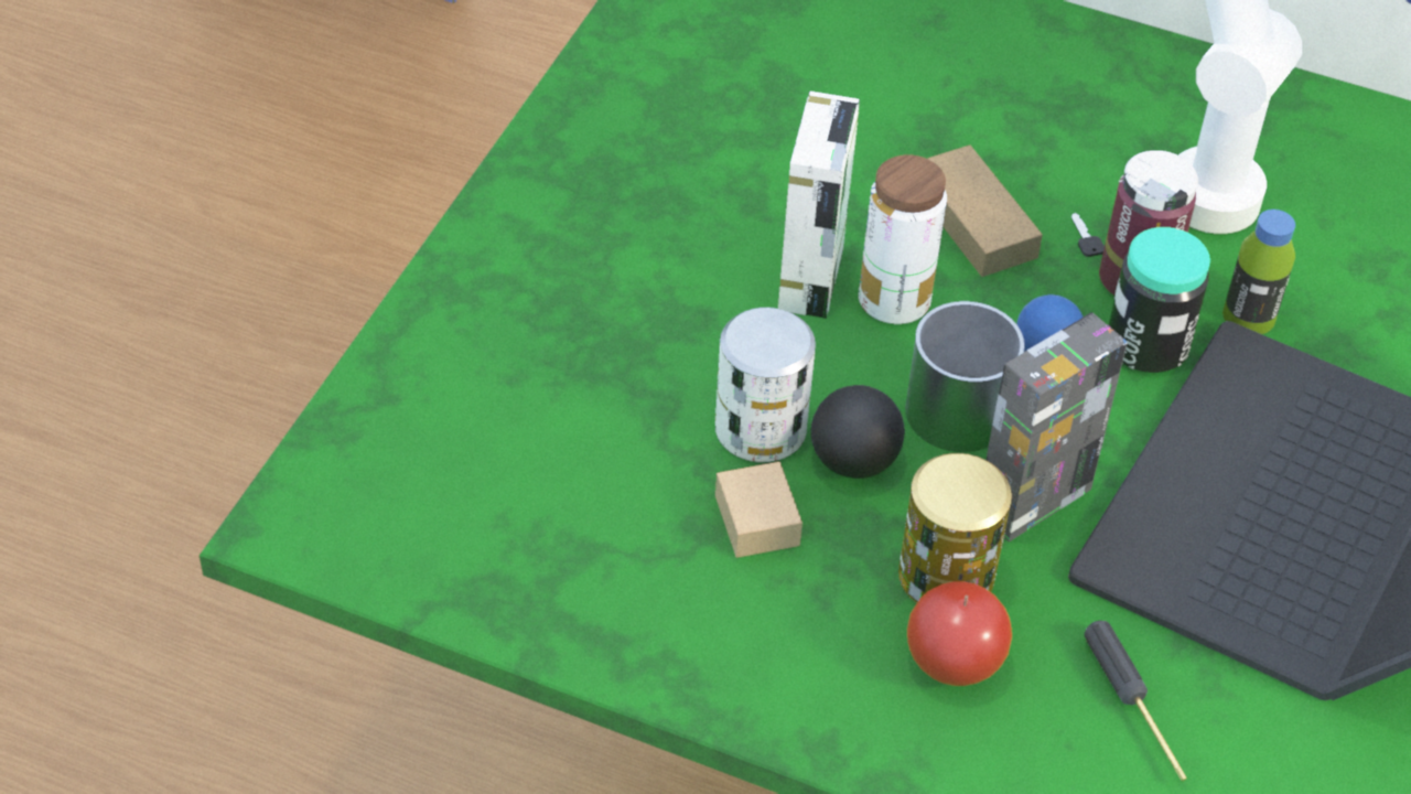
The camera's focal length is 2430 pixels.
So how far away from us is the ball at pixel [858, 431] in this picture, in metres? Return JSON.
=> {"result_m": 1.89}
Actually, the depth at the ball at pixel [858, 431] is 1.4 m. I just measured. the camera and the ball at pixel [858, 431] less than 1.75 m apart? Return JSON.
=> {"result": true}
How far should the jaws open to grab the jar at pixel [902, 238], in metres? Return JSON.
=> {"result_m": 0.04}
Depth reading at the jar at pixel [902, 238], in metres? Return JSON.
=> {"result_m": 1.46}
